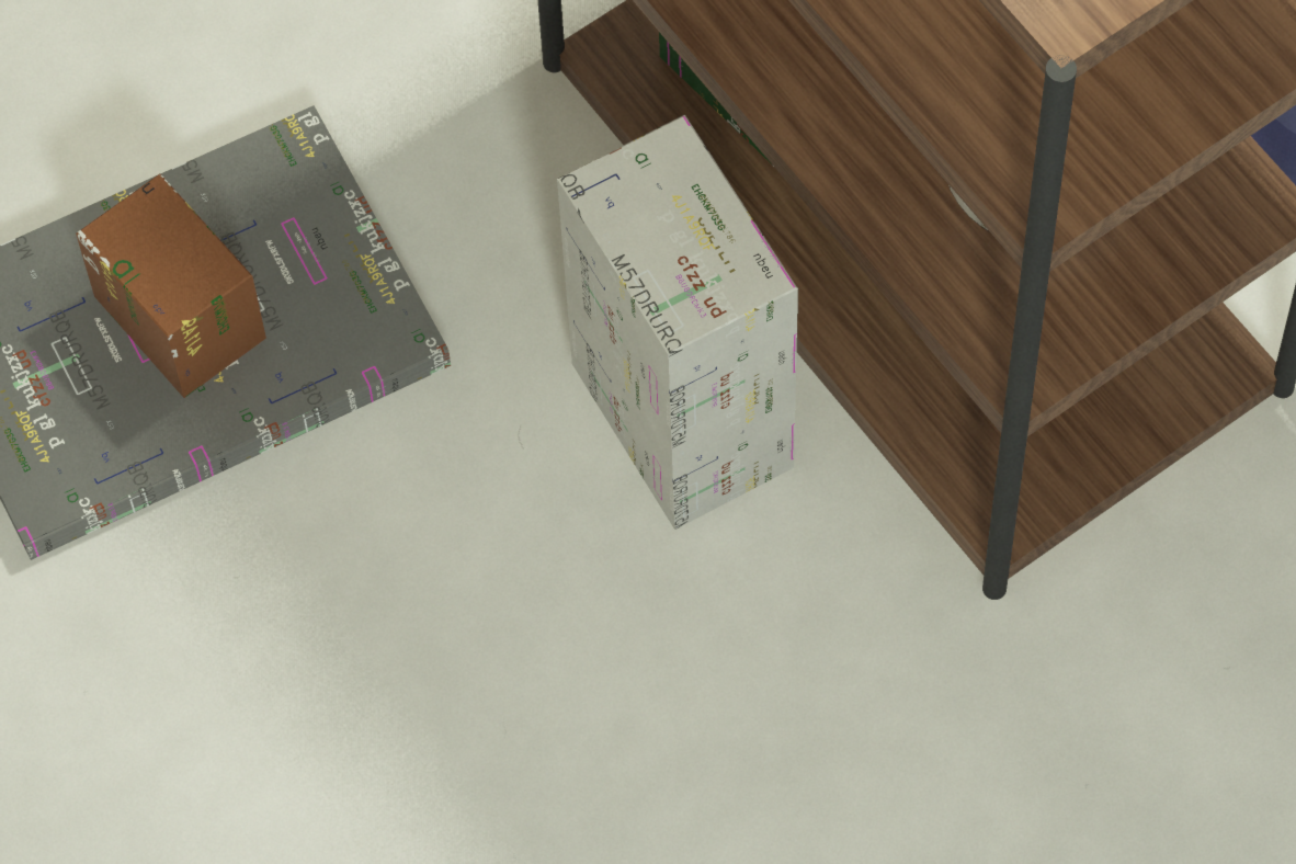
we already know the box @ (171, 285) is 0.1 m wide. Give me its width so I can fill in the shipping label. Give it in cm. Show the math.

Physical size ≈ 10.0 cm (your figure)
There's nothing to calculate: the width is 10.0 cm.
